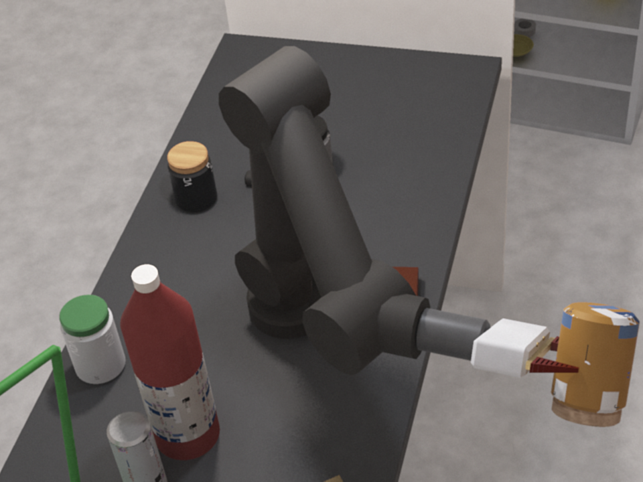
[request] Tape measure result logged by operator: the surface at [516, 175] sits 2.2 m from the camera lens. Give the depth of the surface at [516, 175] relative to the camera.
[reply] 2.2 m.
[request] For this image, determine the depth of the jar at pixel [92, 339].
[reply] Roughly 1.23 m.
